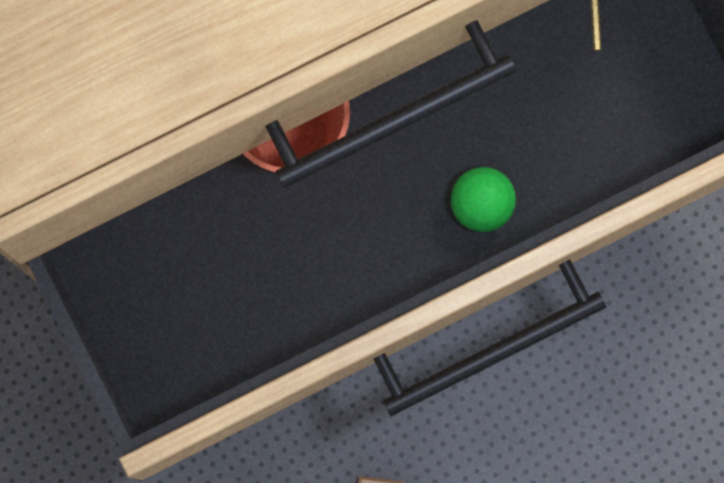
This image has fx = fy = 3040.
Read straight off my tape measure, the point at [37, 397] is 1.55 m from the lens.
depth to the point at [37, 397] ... 1.55 m
